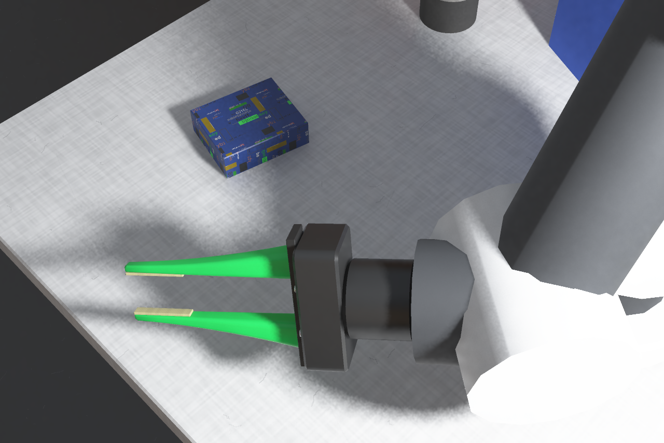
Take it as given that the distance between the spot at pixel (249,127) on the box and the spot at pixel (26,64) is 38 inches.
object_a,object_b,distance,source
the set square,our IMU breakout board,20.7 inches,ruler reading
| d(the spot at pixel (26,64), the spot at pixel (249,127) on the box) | 38 inches |
